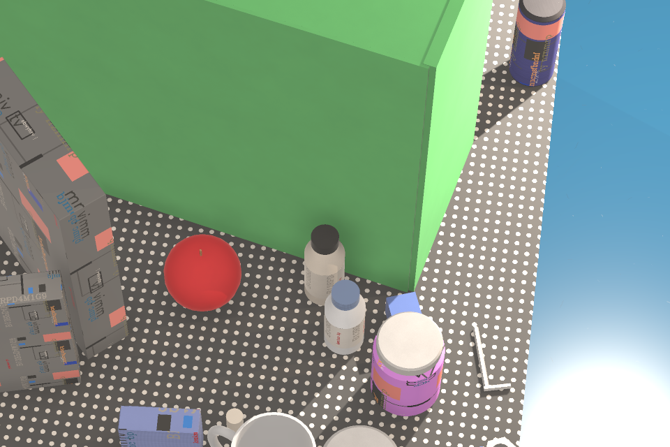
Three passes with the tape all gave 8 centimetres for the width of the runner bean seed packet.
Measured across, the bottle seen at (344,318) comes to 4 centimetres.
